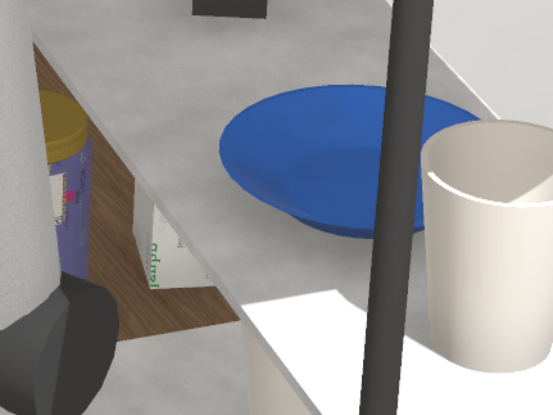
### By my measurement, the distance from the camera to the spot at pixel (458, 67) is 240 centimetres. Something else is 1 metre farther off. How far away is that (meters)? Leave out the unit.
3.4

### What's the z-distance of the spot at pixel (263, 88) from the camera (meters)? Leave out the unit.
1.38

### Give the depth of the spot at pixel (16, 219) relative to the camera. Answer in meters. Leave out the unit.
1.27

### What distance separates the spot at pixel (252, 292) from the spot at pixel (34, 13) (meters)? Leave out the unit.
0.22

